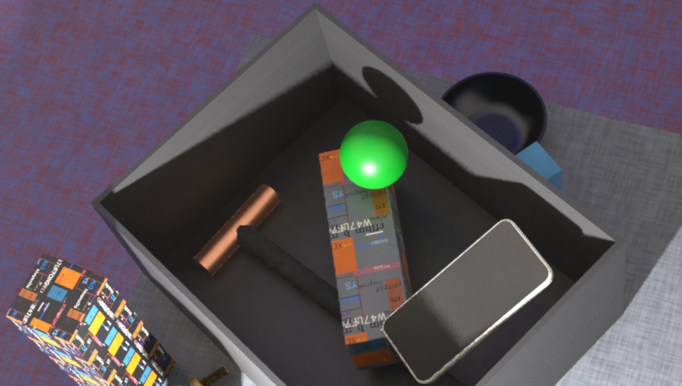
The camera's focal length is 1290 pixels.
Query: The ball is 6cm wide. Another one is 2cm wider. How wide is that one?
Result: 8cm
